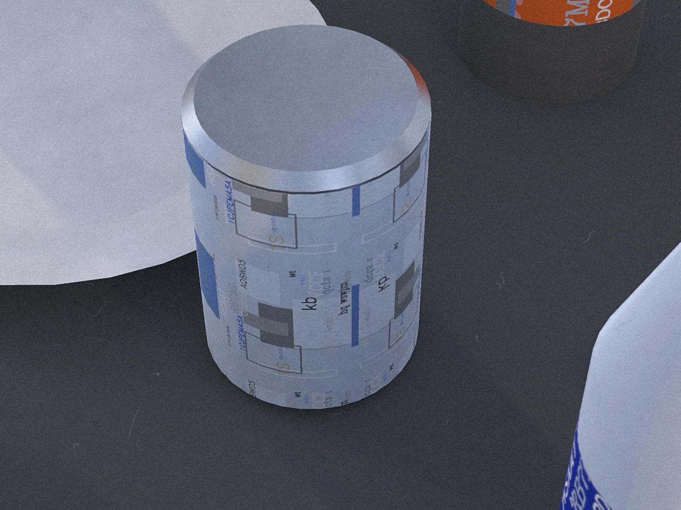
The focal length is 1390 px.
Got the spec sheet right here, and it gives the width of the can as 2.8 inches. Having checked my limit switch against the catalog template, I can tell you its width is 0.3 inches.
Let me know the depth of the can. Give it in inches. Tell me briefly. Depth: 15.3 inches.
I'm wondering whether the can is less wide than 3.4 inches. Yes.
